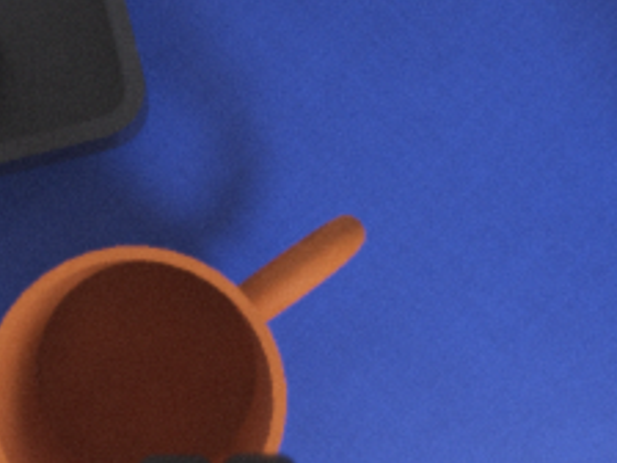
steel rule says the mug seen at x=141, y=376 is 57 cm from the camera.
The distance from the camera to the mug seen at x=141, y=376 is 57 cm.
